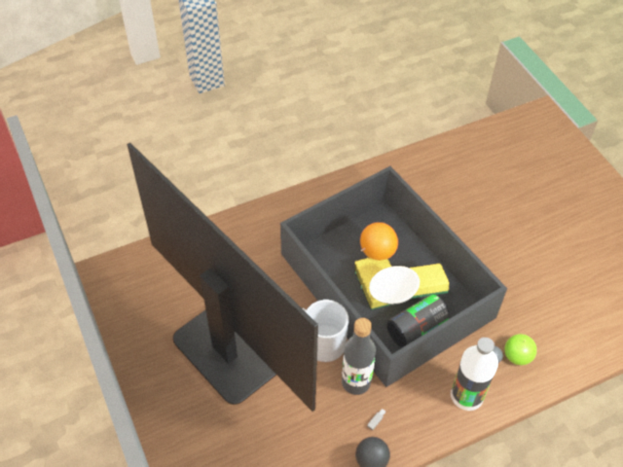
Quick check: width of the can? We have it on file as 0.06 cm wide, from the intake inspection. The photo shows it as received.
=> That 0.06 cm doesn't fit this picture. I'd estimate 0.06 m.
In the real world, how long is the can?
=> 0.13 m
